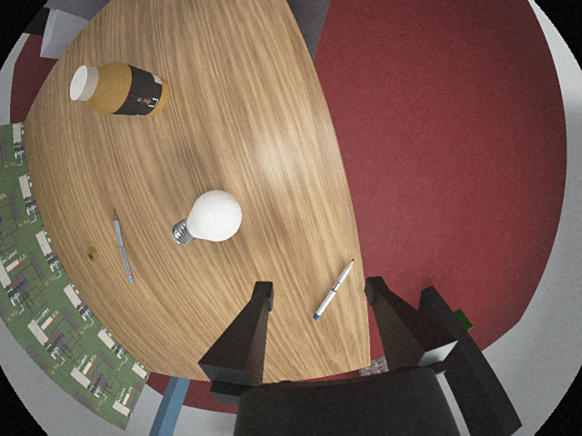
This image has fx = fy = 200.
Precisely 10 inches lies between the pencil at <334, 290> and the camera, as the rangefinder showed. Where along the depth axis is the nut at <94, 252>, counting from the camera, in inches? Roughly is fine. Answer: 10 inches
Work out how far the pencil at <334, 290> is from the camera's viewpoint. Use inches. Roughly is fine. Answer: 10 inches
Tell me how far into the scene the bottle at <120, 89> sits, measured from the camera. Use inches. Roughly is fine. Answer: 4 inches
